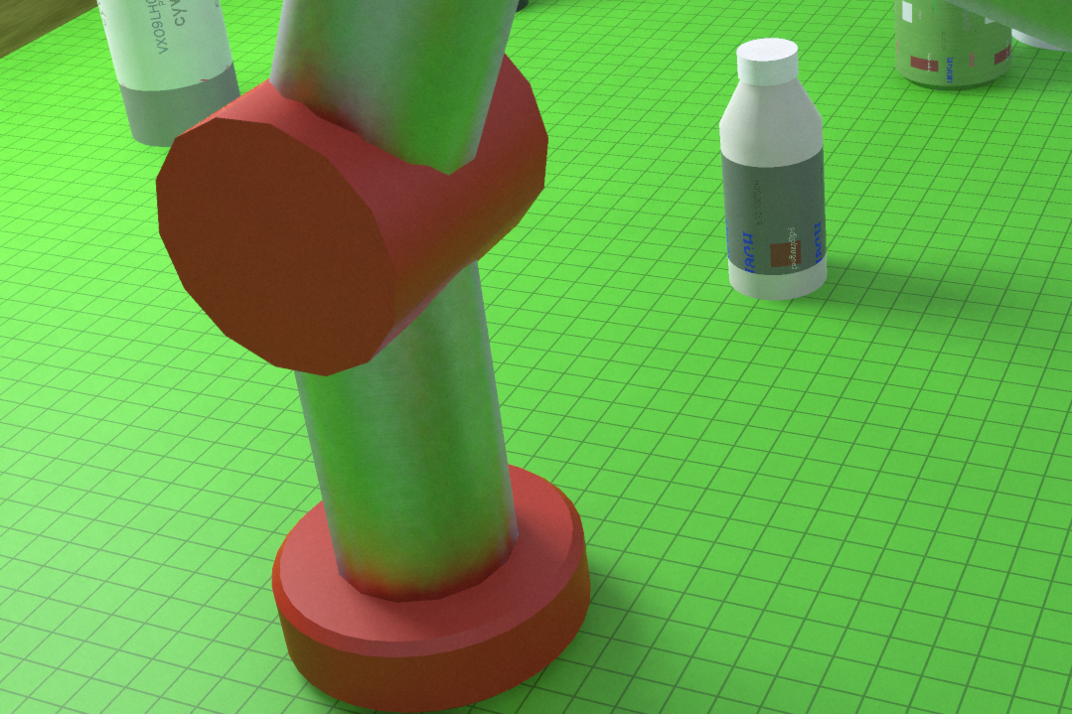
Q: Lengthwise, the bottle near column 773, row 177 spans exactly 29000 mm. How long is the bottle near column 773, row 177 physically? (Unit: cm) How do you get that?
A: 29000 mm can't be right, so I'll go by the picture.
Depth ≈ 84.8 cm
Endpoints: (767, 38), (778, 299)
Size in pixels = √((778 - 767)² + (299 - 38)²) = 261 px
Focal length ≈ 1680 px
Real size = depth · size in pixels / focal length = 84.8 · 261 / 1680 = 13.2 cm
